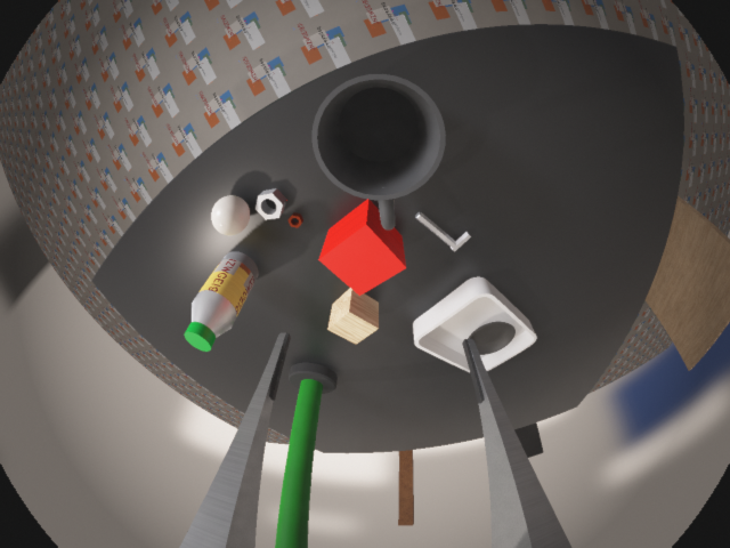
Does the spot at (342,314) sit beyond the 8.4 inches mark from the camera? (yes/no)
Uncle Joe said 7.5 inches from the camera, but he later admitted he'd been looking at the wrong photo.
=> yes
